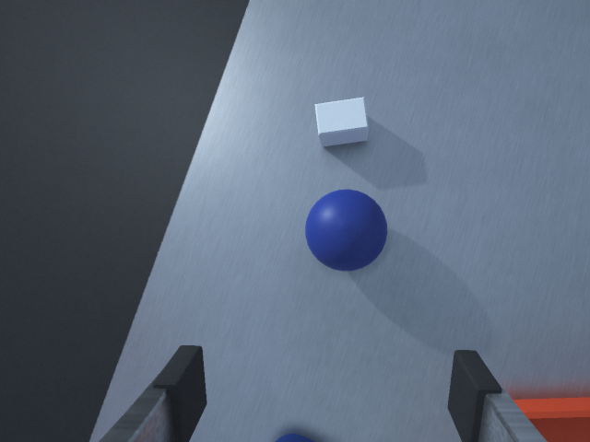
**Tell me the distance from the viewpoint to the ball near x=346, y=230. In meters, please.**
0.238 m.

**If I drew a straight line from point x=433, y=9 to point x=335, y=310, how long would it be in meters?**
0.302 m.

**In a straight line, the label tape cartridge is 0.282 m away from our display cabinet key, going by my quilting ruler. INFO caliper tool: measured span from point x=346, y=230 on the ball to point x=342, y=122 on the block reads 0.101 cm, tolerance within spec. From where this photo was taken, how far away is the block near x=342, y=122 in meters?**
0.281 m.

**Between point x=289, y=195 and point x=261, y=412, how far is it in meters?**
0.195 m.

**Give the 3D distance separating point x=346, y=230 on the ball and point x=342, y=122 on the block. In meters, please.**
That 0.101 cm doesn't fit this picture. I'd estimate 0.101 m.

